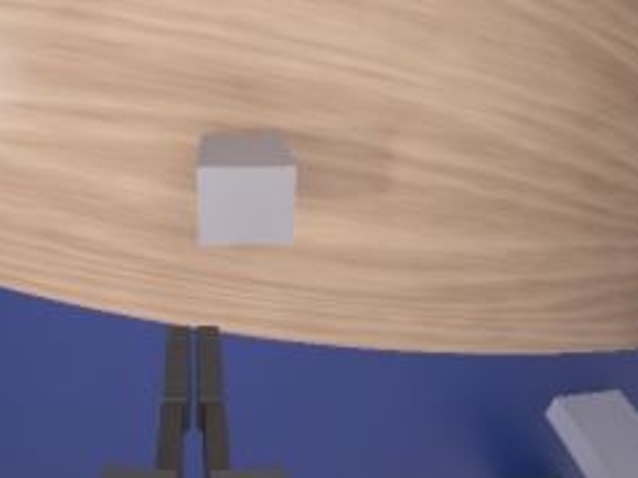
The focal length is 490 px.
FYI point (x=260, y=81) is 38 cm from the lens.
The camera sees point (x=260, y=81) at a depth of 38 cm.
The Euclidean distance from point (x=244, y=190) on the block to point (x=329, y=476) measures 185.9 cm.
